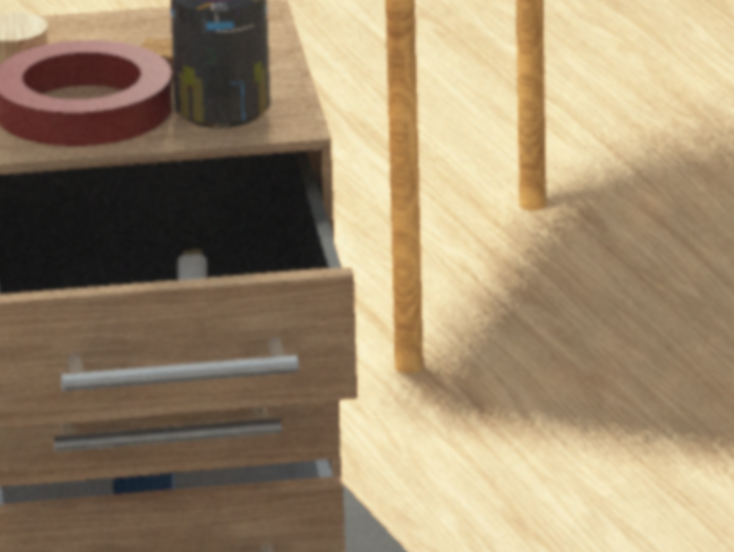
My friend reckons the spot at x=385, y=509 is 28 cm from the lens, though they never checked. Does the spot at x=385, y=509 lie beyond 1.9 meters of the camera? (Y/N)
Y
